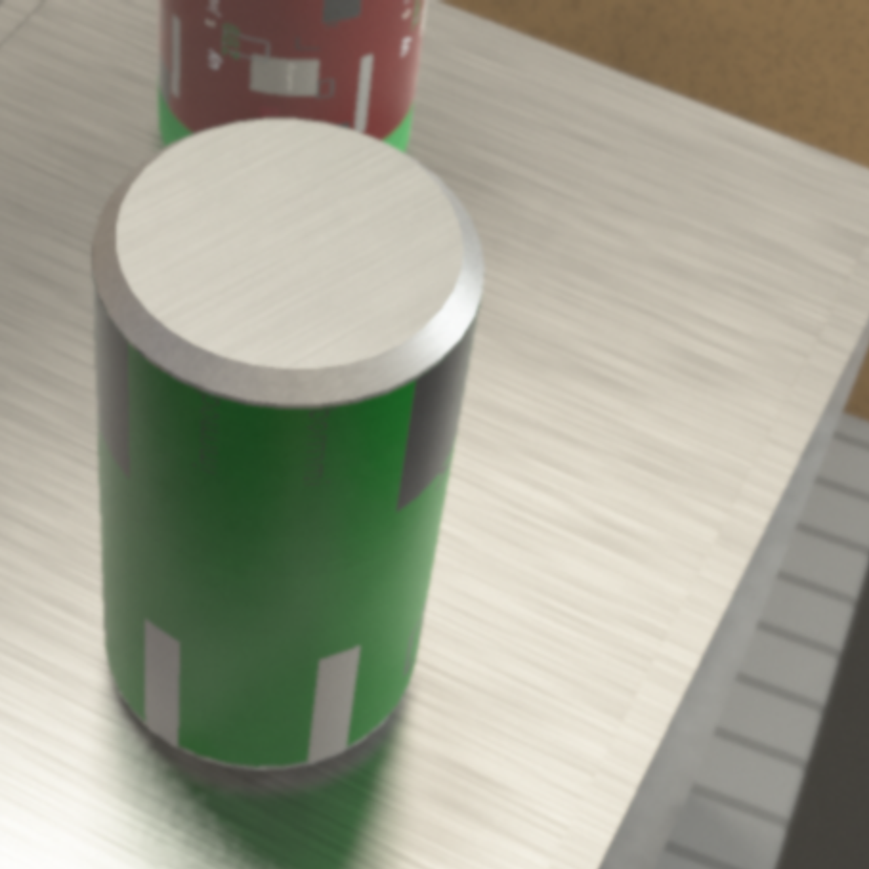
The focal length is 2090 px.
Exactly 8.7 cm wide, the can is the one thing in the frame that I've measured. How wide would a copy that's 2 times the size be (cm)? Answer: Going by the figure you gave, it's 17.4 cm.
